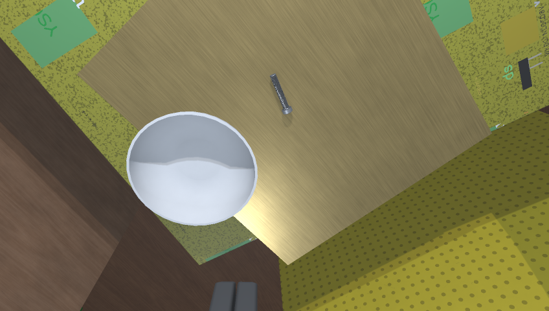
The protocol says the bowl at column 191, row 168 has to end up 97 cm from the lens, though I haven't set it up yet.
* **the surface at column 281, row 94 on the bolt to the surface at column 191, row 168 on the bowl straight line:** 15.2 cm
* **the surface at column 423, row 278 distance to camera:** 65.2 cm
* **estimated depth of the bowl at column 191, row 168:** 41.3 cm
